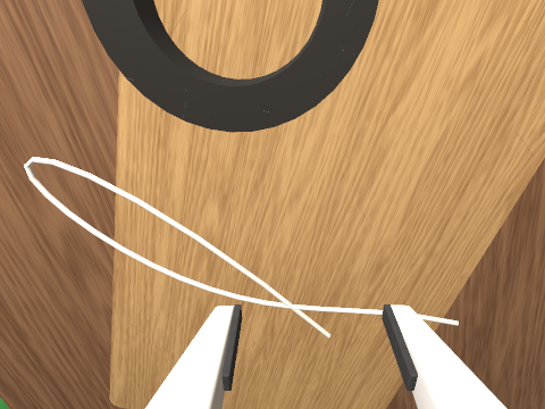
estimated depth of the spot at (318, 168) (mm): 186
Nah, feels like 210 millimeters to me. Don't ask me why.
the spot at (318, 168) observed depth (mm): 186
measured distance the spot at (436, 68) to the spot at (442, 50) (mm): 8
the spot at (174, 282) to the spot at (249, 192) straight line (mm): 84
